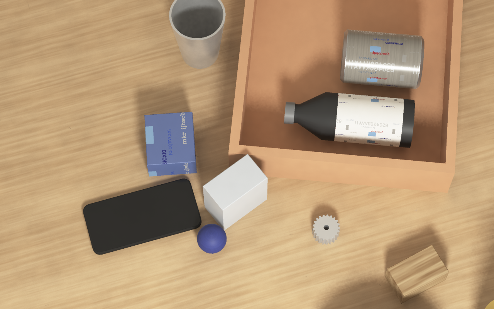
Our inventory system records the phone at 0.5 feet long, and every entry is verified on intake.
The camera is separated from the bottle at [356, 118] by 6.3 feet.
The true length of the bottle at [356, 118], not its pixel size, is 0.6 feet.
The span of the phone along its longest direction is 0.5 feet.
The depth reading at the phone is 6.4 feet.
